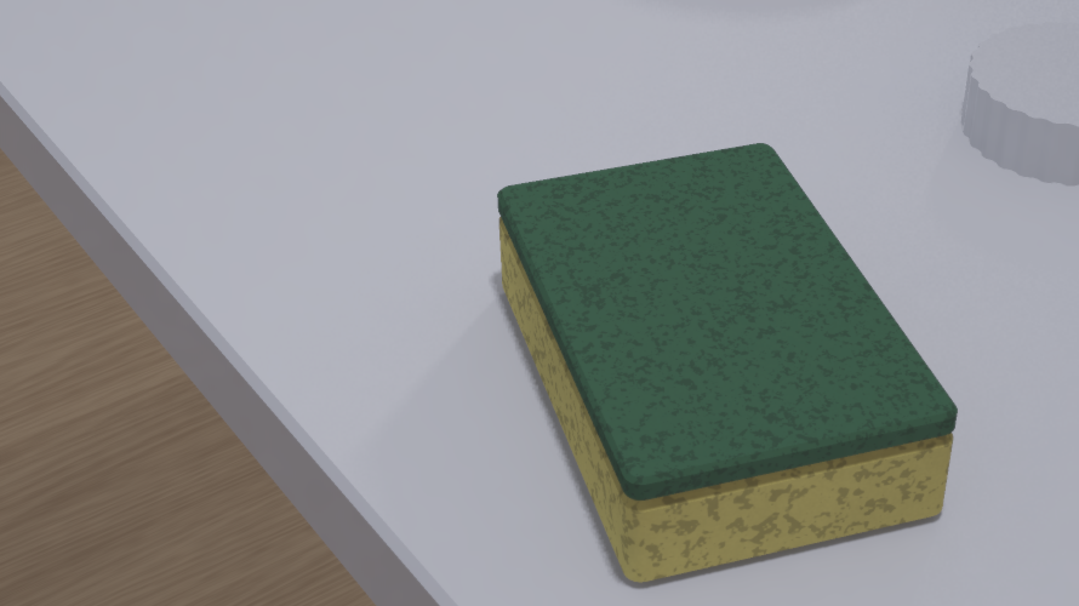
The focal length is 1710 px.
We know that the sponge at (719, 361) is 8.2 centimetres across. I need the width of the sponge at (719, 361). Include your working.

Physical size = 8.2 cm, as given
So the width is 8.2 cm.
